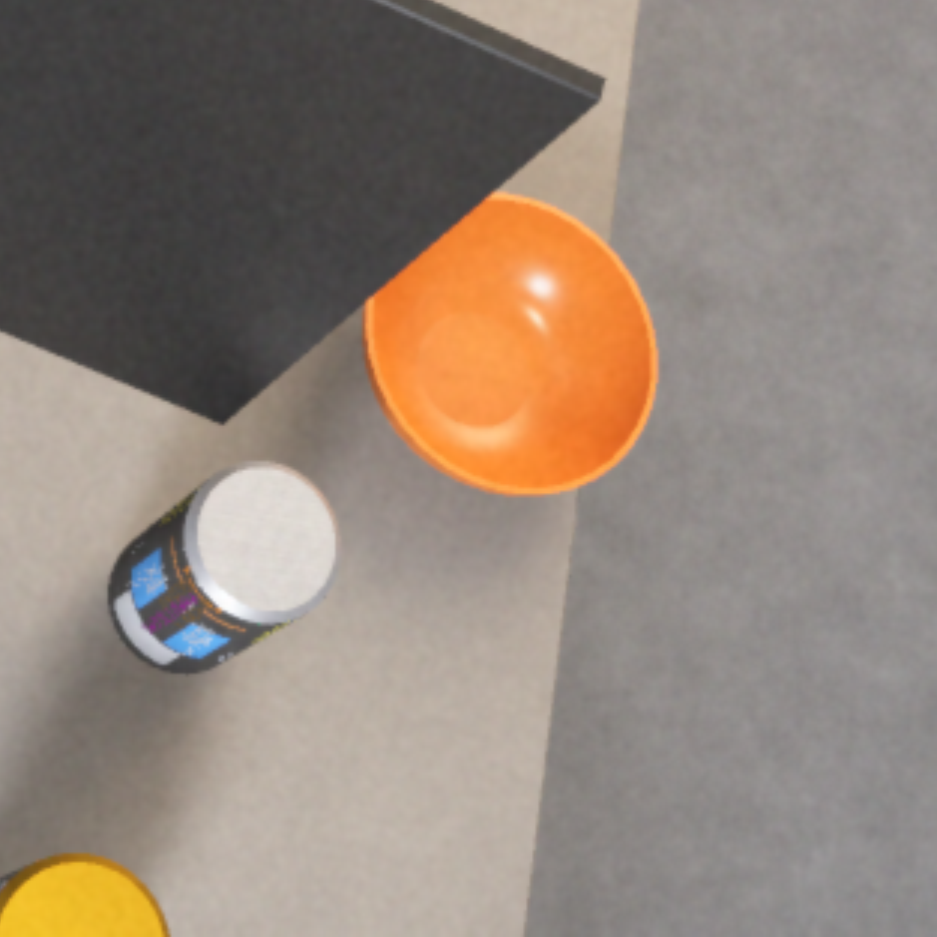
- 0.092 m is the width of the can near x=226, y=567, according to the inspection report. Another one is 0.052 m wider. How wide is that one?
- 0.144 m
